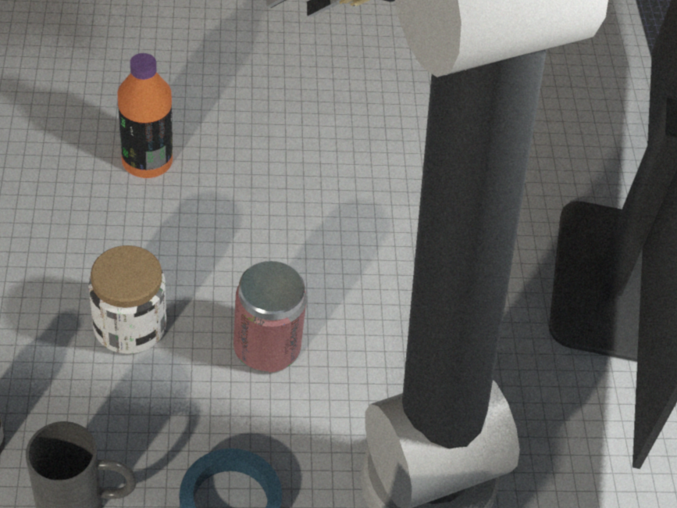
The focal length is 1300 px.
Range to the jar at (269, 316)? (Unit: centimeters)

135.2

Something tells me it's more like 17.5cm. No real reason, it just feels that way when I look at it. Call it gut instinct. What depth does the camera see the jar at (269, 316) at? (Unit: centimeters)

135.2

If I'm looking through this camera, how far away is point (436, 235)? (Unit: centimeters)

106.3

